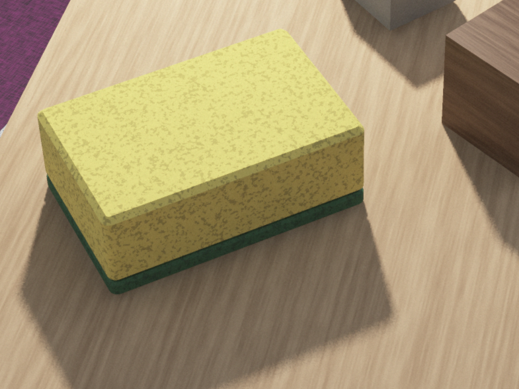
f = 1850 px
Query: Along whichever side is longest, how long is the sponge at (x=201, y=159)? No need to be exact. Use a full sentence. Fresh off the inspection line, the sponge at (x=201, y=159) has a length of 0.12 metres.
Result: The overall length of the sponge at (x=201, y=159) works out to 0.12 metres.
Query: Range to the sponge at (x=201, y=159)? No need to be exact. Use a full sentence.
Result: The sponge at (x=201, y=159) has a depth from the camera of 0.7 metres.
